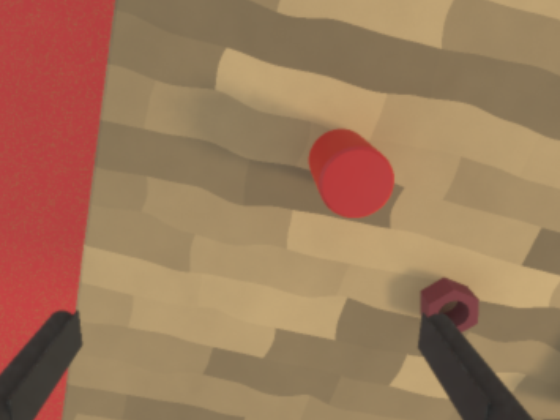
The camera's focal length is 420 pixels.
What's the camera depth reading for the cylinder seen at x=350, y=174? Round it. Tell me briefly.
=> The cylinder seen at x=350, y=174 sits about 17 cm away.
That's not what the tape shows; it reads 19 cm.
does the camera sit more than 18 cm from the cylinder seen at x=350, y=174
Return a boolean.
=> true
